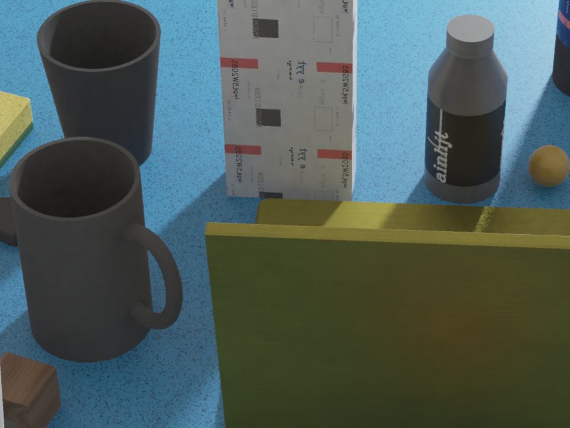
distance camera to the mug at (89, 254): 106.7 centimetres
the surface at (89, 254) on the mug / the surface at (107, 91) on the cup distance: 16.7 centimetres
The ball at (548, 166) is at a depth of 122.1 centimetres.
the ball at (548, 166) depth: 122.1 centimetres
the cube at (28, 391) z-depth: 106 centimetres
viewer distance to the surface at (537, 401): 101.5 centimetres
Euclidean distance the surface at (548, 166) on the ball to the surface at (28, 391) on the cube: 38.2 centimetres
